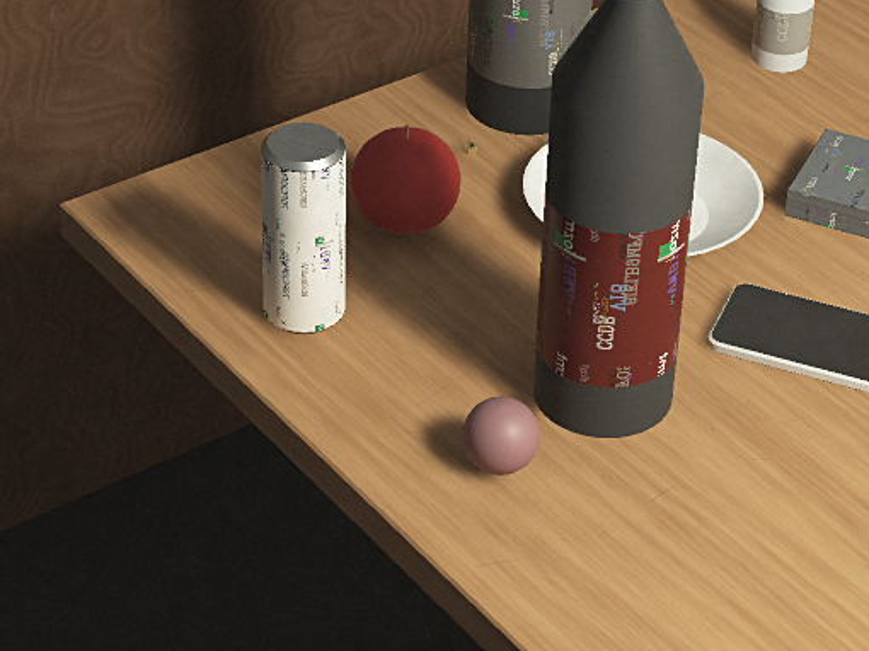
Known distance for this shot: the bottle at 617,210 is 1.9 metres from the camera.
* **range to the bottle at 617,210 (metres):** 1.9
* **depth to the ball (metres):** 1.95
